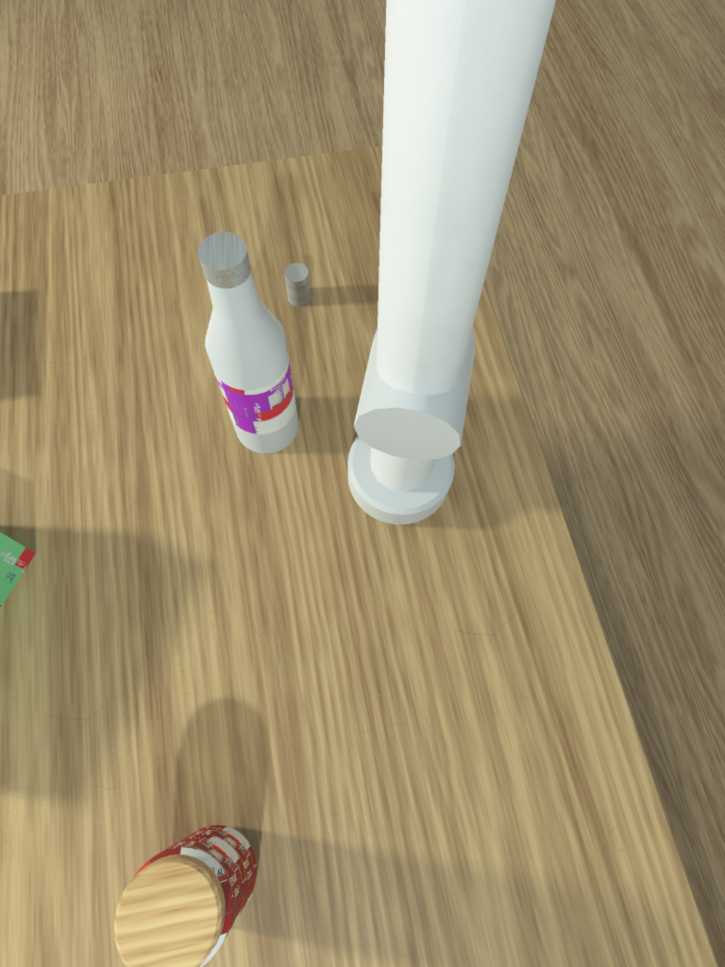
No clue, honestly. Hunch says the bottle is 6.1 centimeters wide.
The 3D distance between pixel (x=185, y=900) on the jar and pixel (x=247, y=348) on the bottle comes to 33.9 centimeters.
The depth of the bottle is 44.6 centimeters.
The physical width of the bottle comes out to 5.7 centimeters.
